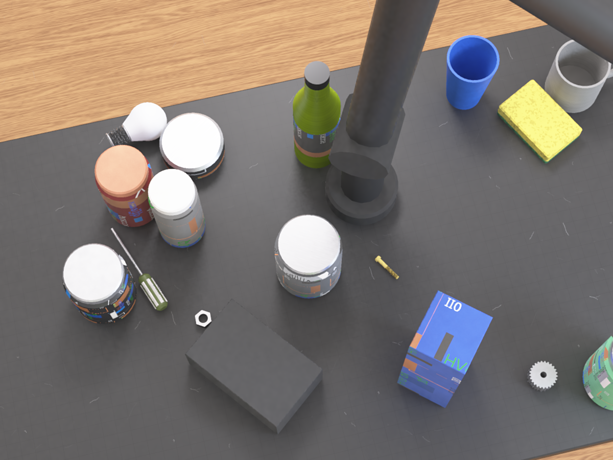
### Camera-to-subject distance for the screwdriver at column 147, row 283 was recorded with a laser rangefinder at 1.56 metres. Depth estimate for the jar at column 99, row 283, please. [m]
1.47 metres

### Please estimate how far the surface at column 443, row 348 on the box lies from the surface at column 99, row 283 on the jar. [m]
0.43 metres

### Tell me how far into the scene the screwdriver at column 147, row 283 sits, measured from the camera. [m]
1.56 metres

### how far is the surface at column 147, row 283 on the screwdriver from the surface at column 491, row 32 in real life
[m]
1.41 metres

